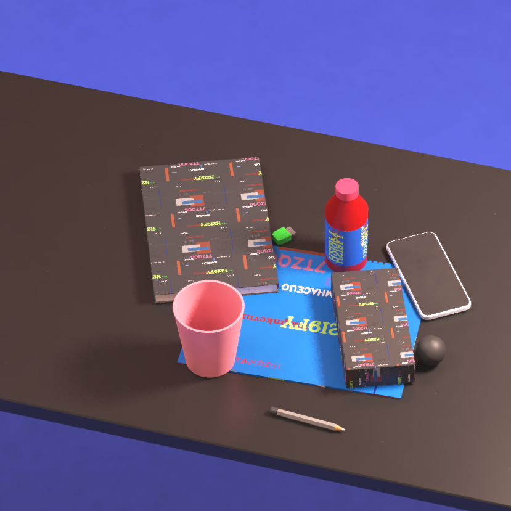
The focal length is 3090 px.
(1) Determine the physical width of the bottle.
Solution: about 0.06 m
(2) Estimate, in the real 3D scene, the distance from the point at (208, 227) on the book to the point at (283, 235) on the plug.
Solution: about 0.1 m
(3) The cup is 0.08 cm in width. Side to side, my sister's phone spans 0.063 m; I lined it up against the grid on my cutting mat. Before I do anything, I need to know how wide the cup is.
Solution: About 0.08 m, going by the photo. Is 0.08 cm a typo?
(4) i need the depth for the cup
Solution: about 4.03 m
